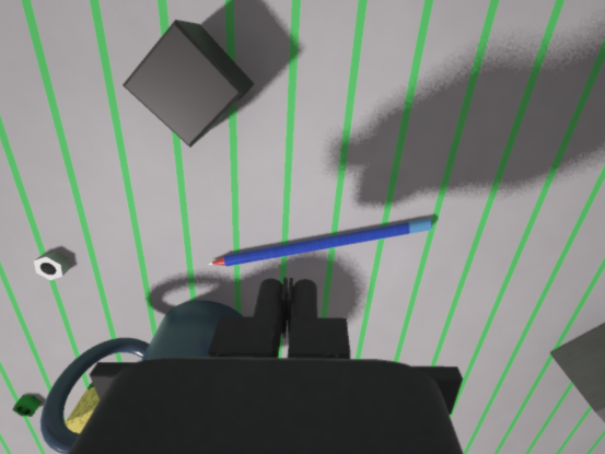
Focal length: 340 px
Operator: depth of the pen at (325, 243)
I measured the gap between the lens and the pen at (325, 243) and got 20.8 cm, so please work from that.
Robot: Depth: 20.8 cm.
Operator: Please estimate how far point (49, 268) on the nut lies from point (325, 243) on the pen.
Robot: I get 17.6 cm.
